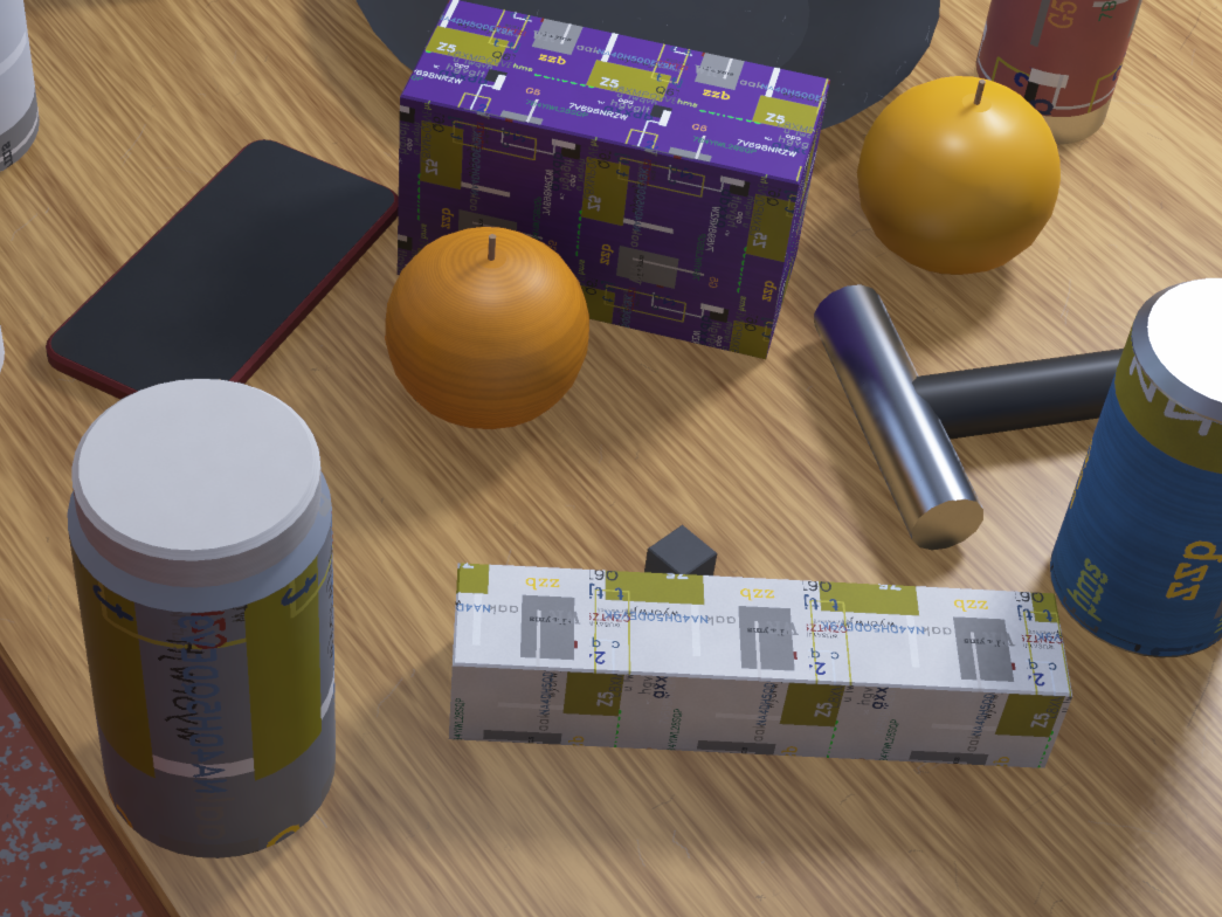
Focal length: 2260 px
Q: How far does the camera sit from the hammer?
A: 81.7 cm
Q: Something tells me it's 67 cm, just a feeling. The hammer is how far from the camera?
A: 81.7 cm
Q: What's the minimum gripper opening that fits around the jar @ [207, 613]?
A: 7 cm
